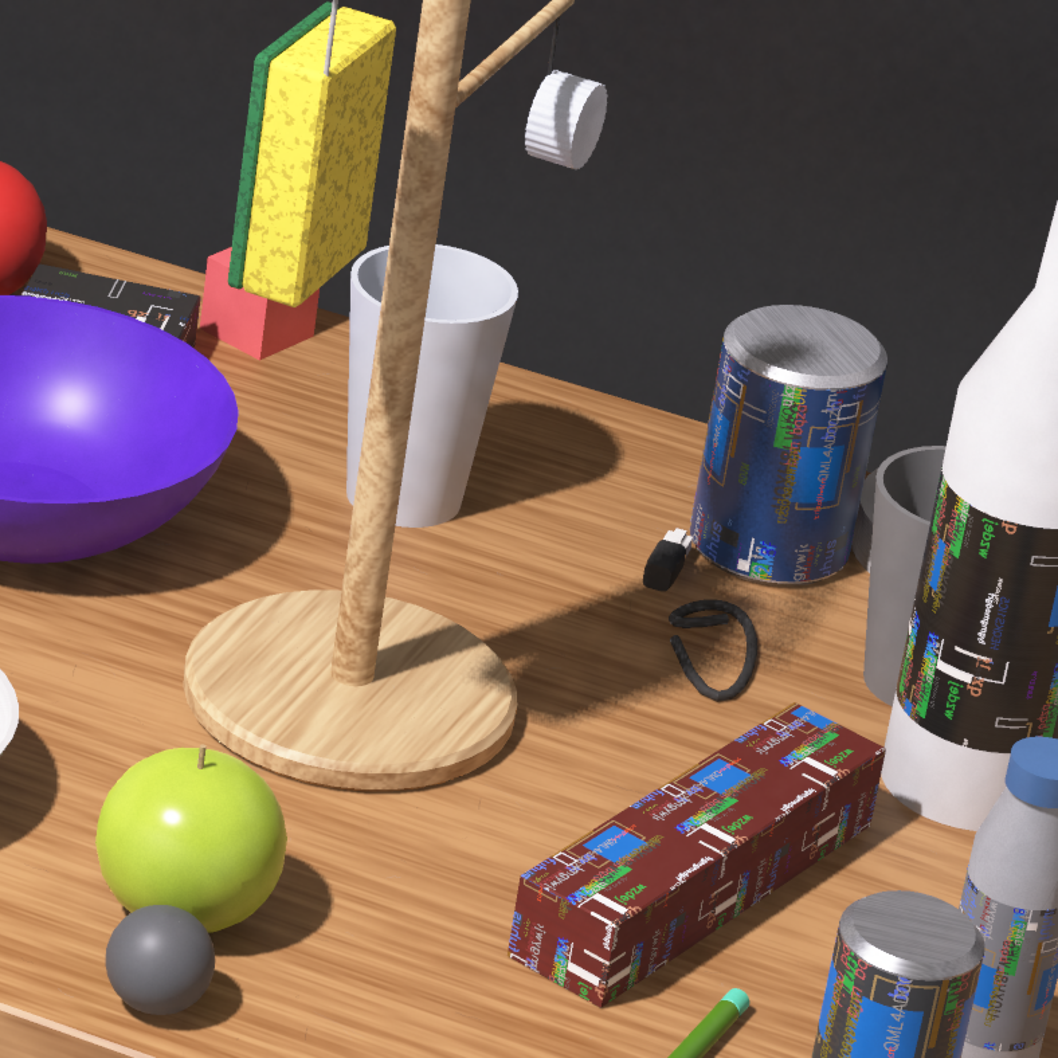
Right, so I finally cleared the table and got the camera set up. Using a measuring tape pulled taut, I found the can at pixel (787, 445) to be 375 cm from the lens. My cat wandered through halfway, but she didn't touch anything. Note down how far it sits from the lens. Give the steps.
Depth = 375.0 cm, as given
Answer: 375.0 cm
